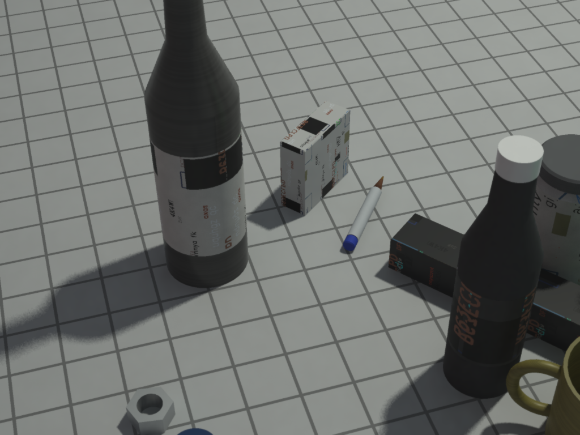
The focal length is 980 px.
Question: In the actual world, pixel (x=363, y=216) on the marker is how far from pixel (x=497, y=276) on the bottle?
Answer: approx. 253 mm

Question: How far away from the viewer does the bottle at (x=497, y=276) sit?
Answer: approx. 696 mm

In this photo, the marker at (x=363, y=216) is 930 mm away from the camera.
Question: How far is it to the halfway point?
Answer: 465 mm

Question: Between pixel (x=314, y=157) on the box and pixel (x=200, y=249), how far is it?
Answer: approx. 148 mm

